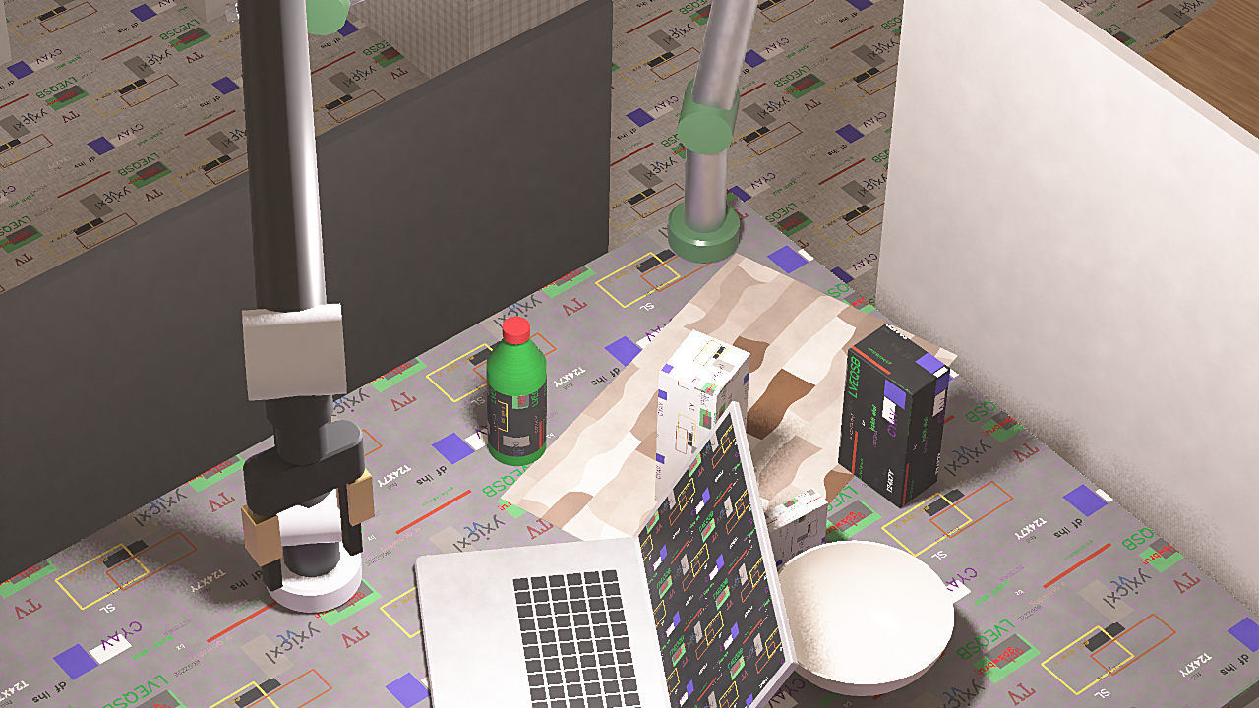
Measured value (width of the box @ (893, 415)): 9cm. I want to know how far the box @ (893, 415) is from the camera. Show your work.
Real size = 9.0 cm (from the question)
Endpoints: (843, 410), (943, 421)
Size in pixels = √((943 - 843)² + (421 - 410)²) = 101 px
Focal length ≈ 3390 px
Distance from the camera = focal length · real size / size in pixels = 3390 · 9.0 / 101 = 302.1 cm
